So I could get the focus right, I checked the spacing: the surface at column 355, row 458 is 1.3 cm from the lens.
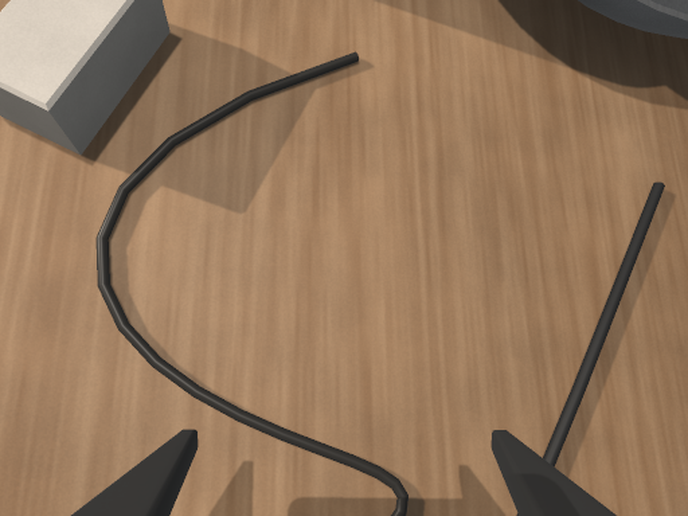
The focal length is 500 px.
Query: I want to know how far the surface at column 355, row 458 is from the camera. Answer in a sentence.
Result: I think there's been a mix-up: it looks like 16.1 cm, not 1.3 cm.
